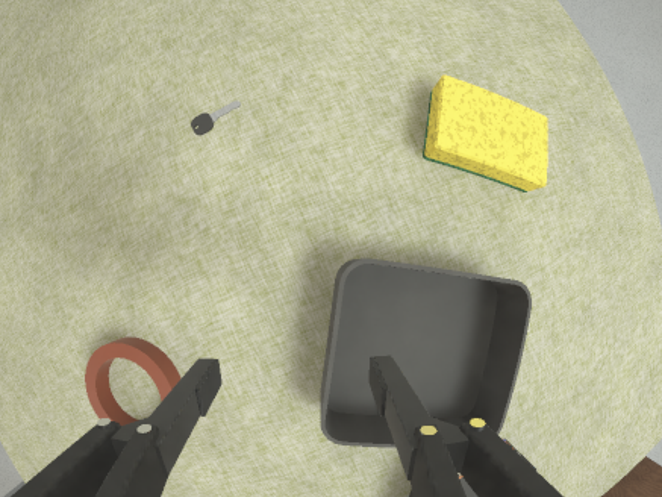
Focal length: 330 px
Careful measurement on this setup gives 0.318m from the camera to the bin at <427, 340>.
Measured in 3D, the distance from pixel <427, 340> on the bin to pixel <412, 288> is 0.057m.
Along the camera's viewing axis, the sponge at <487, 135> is 0.289m out.
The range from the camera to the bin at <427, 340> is 0.318m.
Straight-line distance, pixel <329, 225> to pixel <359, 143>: 0.091m.
